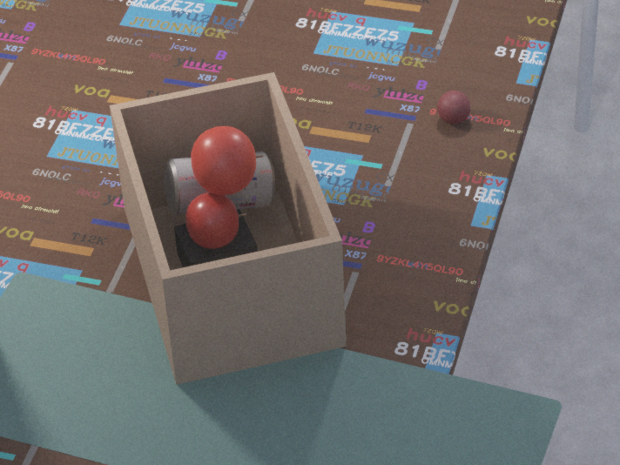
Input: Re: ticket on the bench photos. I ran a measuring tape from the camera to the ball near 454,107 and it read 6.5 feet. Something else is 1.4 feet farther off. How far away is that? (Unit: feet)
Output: 7.9 feet.
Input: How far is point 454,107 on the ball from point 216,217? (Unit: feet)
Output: 1 foot.
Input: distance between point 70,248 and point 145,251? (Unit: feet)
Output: 0.5 feet.
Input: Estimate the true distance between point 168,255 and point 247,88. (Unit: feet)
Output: 0.6 feet.
